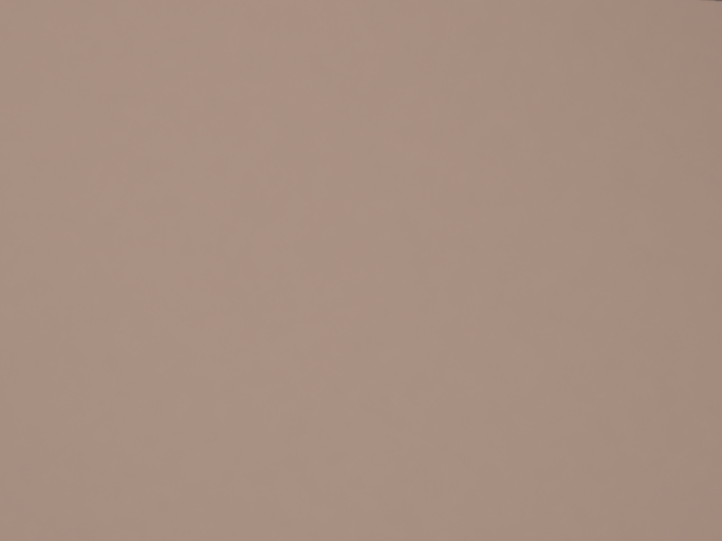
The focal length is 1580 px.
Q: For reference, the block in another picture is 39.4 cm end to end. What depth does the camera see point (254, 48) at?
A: about 34.4 cm
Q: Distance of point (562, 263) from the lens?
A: about 31.2 cm
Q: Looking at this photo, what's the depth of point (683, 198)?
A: about 32.1 cm
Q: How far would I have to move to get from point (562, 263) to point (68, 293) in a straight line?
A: about 9.8 cm
